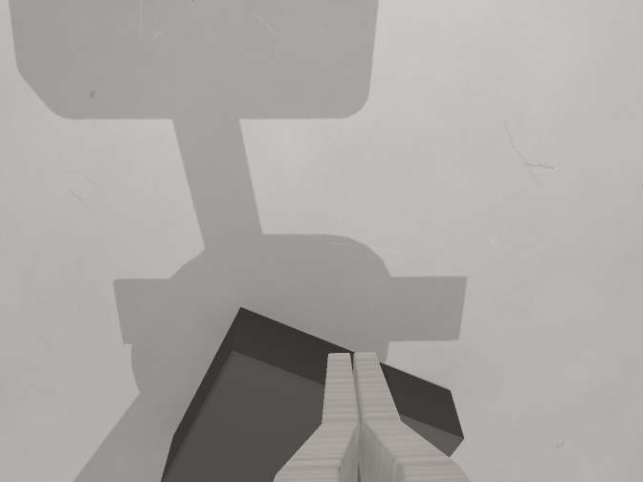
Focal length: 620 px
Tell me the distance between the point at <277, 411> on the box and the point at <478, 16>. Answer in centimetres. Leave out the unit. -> 11.4
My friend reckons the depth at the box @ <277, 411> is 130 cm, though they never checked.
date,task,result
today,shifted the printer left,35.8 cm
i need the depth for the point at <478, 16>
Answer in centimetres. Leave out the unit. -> 14.6
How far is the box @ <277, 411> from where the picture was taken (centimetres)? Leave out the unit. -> 17.2
